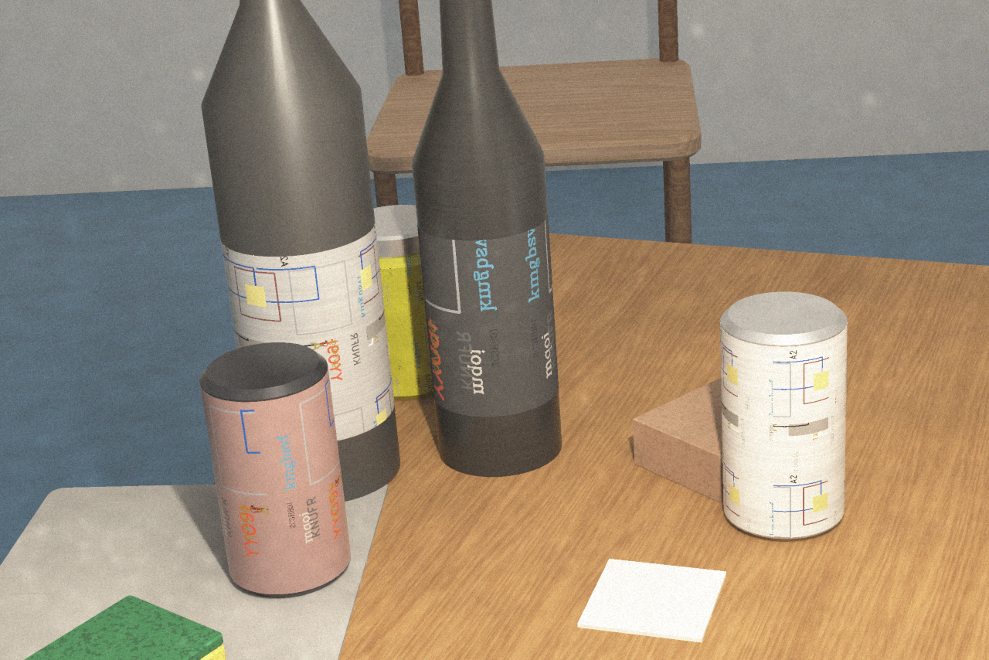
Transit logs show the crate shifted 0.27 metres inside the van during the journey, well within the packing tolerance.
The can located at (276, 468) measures 0.065 metres across.
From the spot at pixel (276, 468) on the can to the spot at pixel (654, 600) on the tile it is 0.203 metres.
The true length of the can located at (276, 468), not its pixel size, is 0.133 metres.
